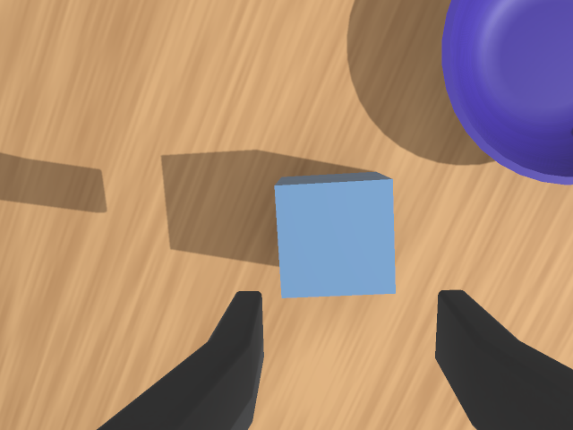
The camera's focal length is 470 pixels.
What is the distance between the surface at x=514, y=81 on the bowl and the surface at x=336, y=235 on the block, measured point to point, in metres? roughly 0.101 m
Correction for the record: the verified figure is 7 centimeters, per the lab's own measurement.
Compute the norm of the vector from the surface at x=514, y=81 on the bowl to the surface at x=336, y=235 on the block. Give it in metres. 0.07 m
